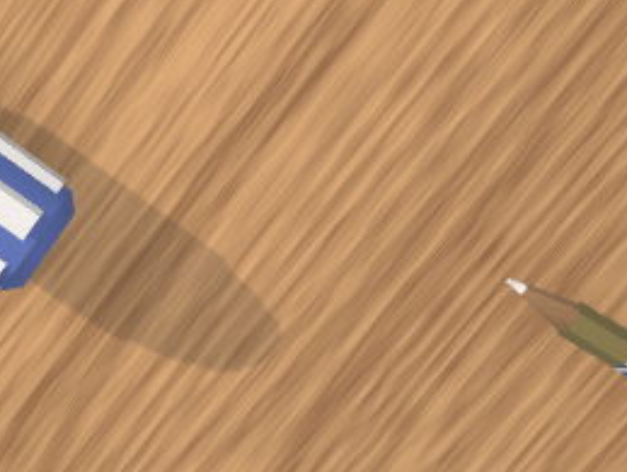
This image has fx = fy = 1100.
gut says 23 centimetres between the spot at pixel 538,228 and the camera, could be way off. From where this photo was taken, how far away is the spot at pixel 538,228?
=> Roughly 23.6 centimetres
